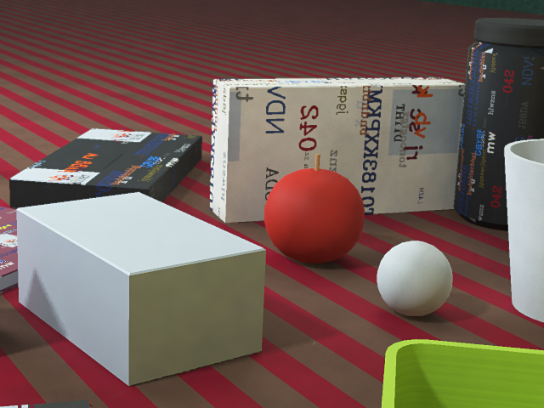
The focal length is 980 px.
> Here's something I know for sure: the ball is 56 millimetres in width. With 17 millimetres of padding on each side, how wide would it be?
90 millimetres
